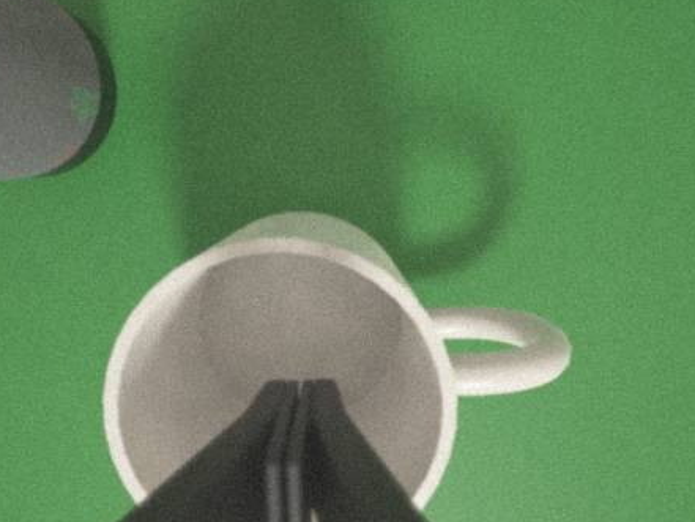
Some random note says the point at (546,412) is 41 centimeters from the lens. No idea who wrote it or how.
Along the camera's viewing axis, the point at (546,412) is 22 centimeters out.
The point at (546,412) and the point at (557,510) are 3.8 centimeters apart.
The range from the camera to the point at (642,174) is 20.8 centimeters.
